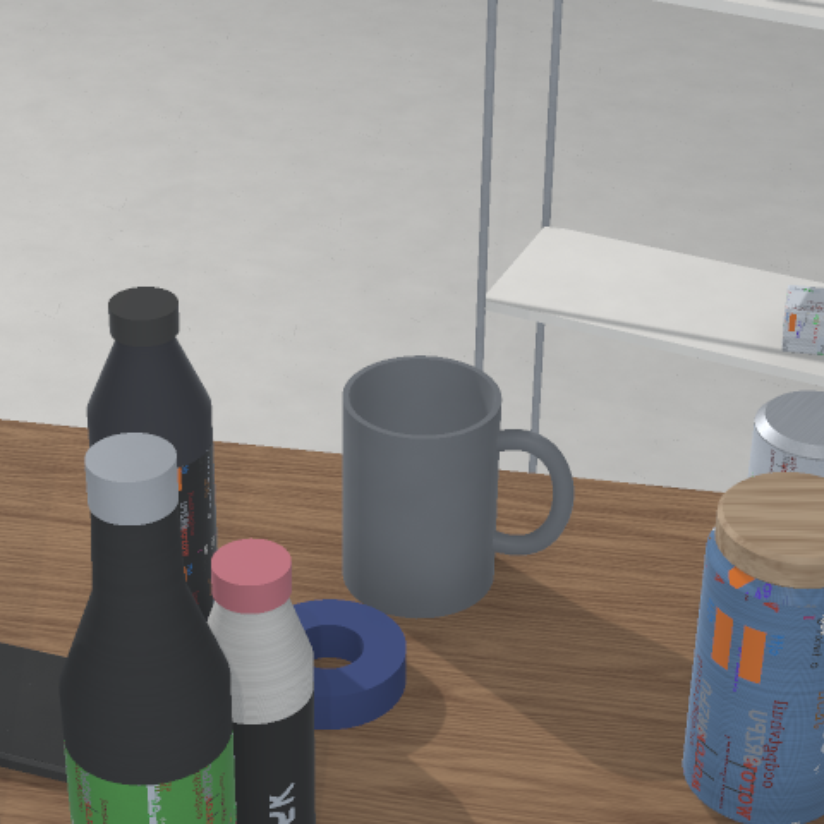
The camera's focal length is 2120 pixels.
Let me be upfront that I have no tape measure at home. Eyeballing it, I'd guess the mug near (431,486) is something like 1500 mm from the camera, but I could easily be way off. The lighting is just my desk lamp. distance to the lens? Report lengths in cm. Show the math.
Physical size: about 10.7 cm
Opposite edges: (342, 486), (572, 486)
Apparent size = 572 - 342 = 230 px
Distance = focal length * physical size / apparent size = 2120 * 10.7 / 230 = 98.6 cm
